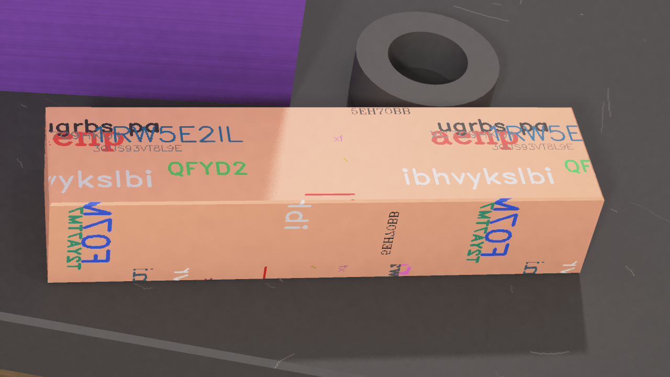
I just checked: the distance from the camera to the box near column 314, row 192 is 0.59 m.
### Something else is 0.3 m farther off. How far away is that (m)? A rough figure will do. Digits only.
0.89

